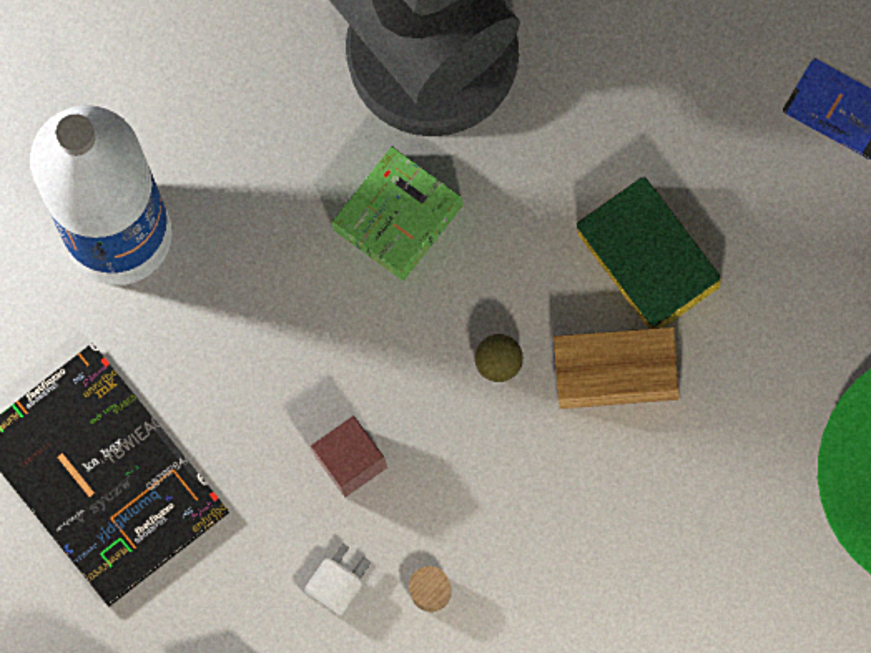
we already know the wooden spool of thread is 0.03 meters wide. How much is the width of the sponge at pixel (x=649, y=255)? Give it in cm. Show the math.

Distance: about 534.4 cm
Edge pixels: (613, 281), (683, 228)
Apparent size = sqrt((683 - 613)^2 + (281 - 228)^2) = 88 px
Focal length: about 6510 px
Real size = distance * apparent size / focal length = 534.4 * 88 / 6510 = 7.2 cm
